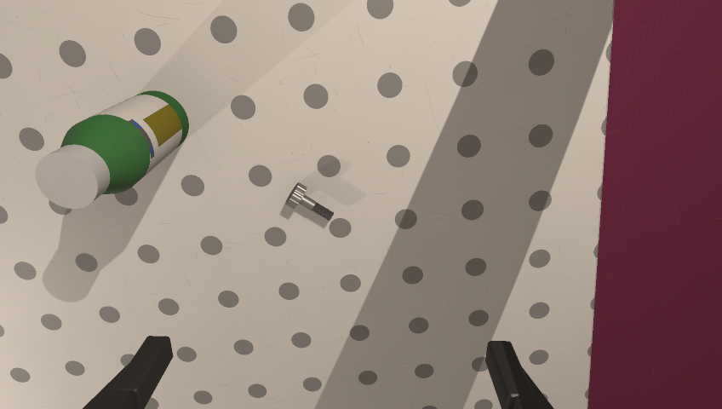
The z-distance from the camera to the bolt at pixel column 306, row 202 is 0.36 m.
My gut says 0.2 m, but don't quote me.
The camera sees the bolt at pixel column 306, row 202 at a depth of 0.36 m.
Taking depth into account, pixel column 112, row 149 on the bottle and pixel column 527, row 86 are 0.27 m apart.
